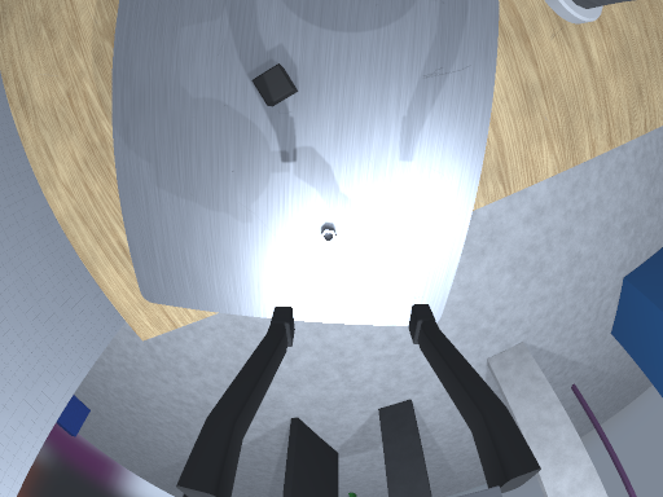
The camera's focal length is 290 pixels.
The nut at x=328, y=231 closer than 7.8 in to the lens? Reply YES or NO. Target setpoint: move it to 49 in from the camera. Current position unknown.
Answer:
NO.
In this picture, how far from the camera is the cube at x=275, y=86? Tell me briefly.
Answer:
7.4 in, roughly.
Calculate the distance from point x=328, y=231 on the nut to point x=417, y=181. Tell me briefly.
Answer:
That's roughly 3.5 in.
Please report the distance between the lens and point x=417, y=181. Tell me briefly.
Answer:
9.6 in.
